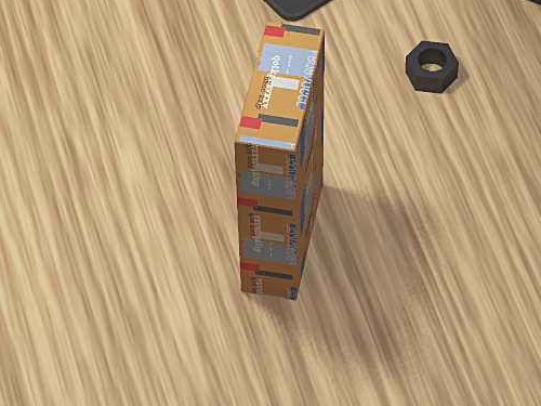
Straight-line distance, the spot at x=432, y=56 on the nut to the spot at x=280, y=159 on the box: 0.27 meters.
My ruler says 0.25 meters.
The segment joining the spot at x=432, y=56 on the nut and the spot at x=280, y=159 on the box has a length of 0.25 meters.
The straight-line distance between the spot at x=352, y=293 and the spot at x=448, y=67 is 0.18 meters.
